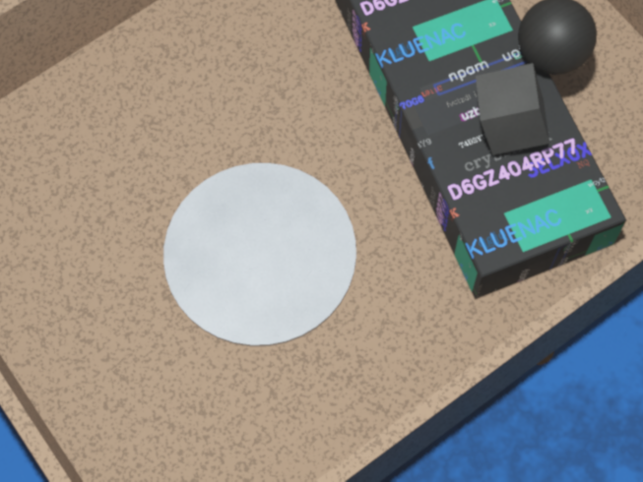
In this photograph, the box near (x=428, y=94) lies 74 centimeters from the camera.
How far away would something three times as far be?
222 centimeters
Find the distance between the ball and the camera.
70.9 centimeters
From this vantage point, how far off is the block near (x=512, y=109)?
69 centimeters
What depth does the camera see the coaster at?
74.6 centimeters
